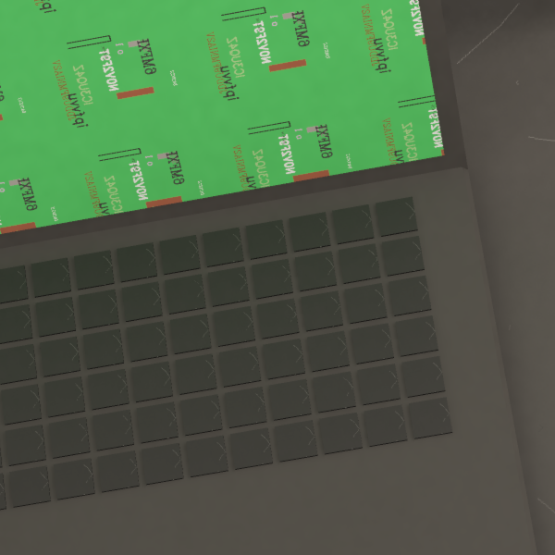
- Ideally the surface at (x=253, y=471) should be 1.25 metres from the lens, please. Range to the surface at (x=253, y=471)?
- around 1.31 metres
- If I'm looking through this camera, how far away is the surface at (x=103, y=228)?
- around 1.36 metres
